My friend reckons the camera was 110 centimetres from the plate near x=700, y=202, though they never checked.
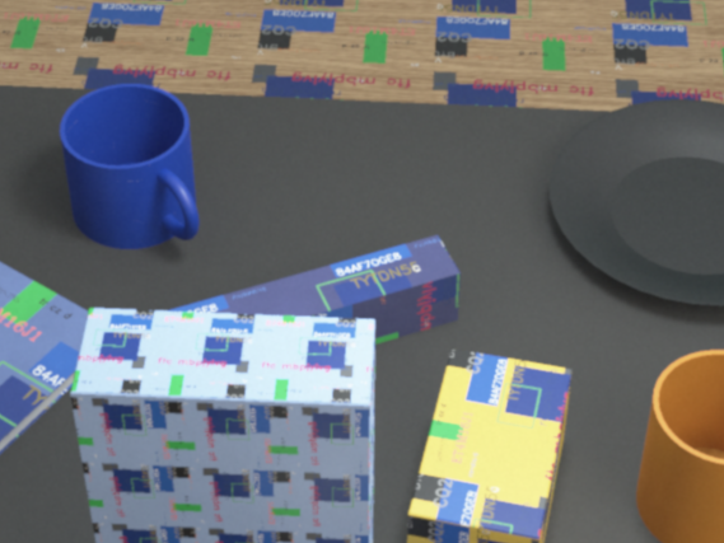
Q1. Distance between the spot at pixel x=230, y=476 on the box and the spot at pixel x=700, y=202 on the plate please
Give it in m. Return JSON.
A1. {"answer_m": 0.502}

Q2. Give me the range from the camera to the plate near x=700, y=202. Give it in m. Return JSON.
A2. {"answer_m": 1.273}

